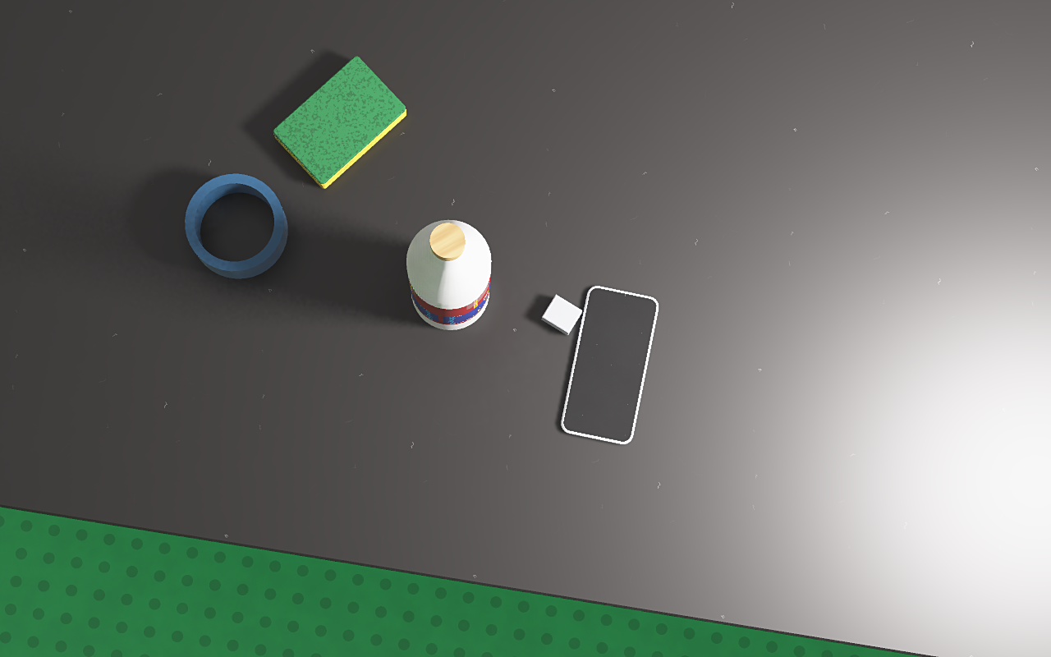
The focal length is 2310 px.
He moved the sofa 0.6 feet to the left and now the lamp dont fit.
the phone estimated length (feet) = 0.5
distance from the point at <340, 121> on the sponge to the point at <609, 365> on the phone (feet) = 1.2
